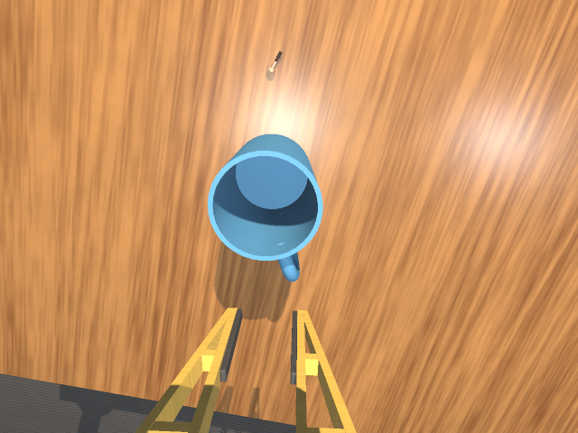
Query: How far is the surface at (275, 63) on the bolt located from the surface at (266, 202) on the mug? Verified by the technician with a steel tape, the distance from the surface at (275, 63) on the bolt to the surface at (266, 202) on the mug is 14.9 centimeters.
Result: 14.9 centimeters.
